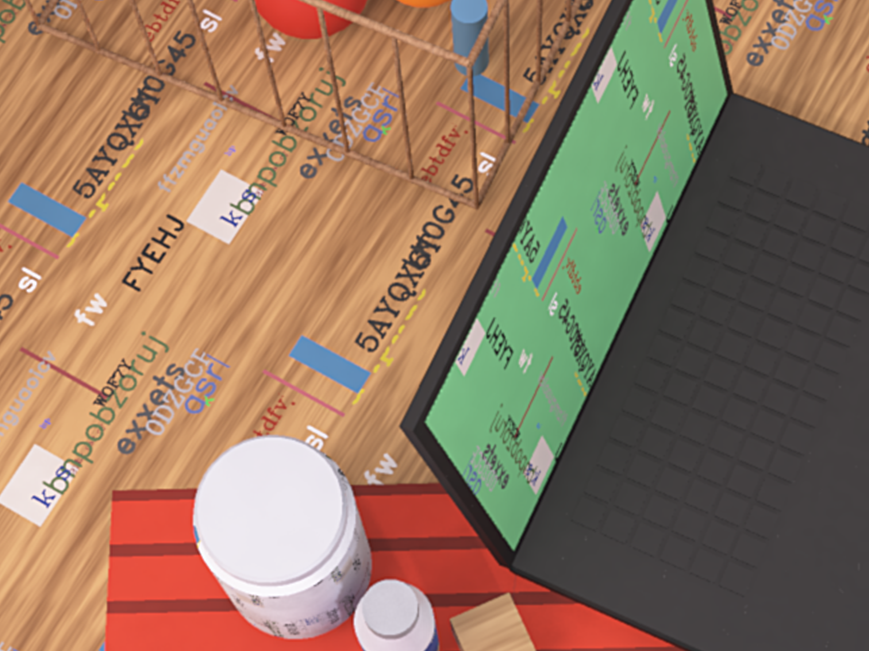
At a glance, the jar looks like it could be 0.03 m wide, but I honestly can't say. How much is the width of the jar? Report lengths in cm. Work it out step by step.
Distance ≈ 100.0 cm
Edge pixels: (206, 562), (357, 512)
Apparent size = √((357 − 206)² + (562 − 512)²) = 159 px
Focal length ≈ 1870 px
True size = distance × apparent size / focal length = 100.0 × 159 / 1870 = 8.5 cm
